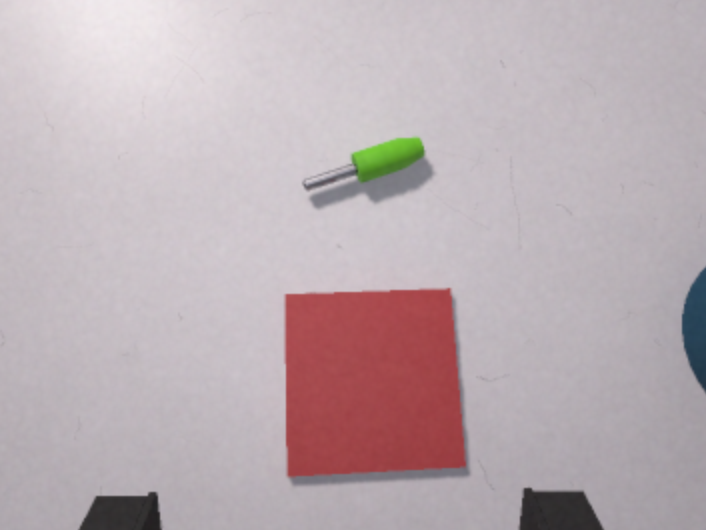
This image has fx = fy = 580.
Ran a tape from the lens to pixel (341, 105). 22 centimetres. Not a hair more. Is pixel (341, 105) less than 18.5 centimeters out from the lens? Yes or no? No.
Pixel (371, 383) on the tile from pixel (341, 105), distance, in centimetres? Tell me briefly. 10.4 centimeters
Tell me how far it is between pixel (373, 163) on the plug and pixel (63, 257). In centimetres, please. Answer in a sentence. It comes to 11.5 centimeters.
